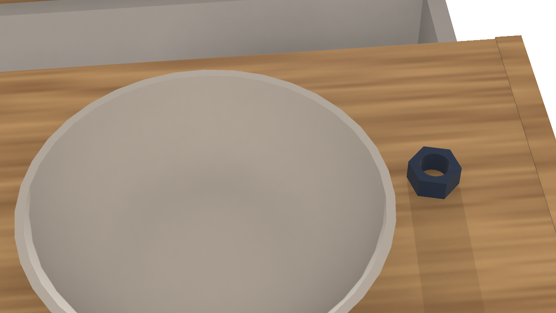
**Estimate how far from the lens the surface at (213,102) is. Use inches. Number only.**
16.6

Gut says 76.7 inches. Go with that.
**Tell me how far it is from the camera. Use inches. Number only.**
16.6

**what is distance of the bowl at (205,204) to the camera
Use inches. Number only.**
16

